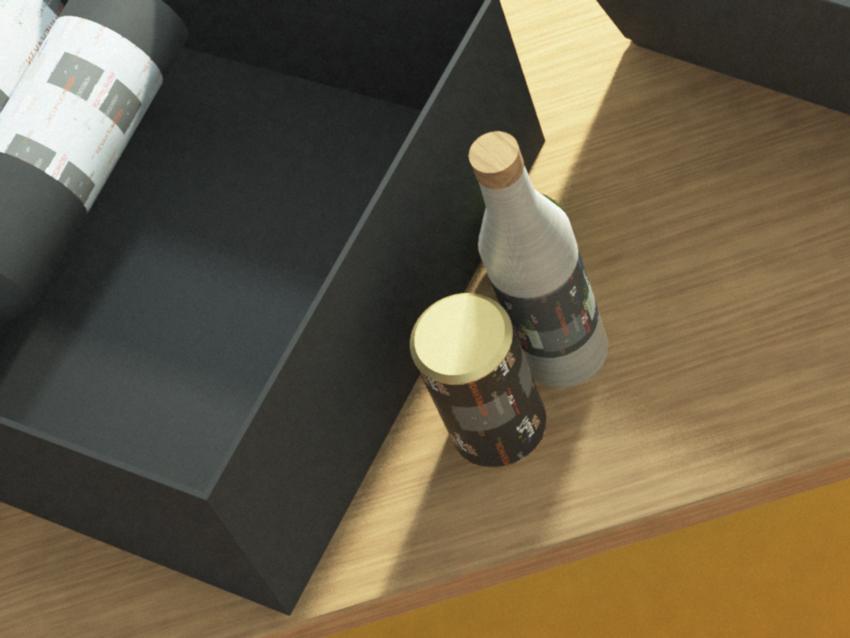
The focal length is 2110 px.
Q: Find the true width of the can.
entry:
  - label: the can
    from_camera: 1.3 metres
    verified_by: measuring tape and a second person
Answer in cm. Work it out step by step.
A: Distance = 130.0 cm (your figure)
Edges: (433, 403), (525, 358)
Apparent span = √((525 - 433)² + (403 - 358)²) = 102 px
True span = distance × apparent span / focal length = 130.0 × 102 / 2110 = 6.3 cm
